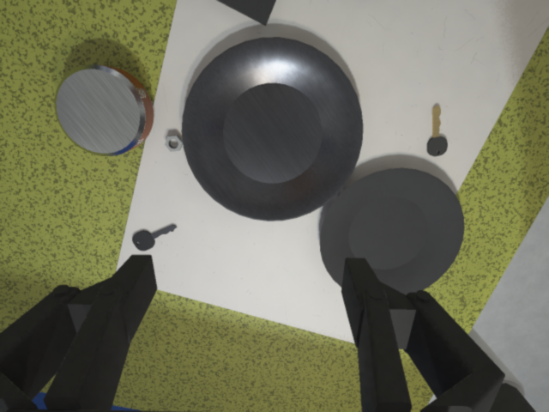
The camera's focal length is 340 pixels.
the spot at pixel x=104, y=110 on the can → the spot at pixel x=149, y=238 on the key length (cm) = 15.2
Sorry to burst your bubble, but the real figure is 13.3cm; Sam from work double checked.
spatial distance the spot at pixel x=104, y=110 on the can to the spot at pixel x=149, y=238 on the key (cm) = 13.3
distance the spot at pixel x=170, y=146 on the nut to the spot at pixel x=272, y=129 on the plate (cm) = 9.7
